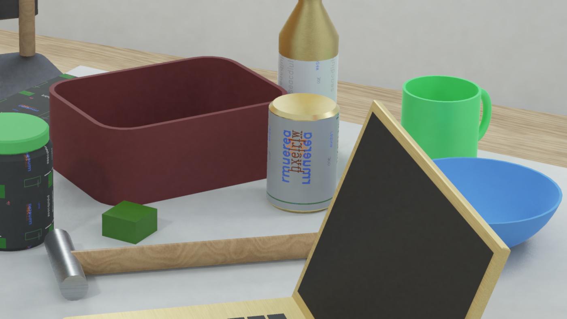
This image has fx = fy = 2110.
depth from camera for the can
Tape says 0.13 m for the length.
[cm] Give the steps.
Actual span = 13.0 cm (from the question)
Endpoints: (301, 213), (304, 93)
Span in pixels = √((304 - 301)² + (213 - 93)²) = 120 px
Distance from the camera = focal length × actual span / span in pixels = 2110 × 13.0 / 120 = 228.6 cm
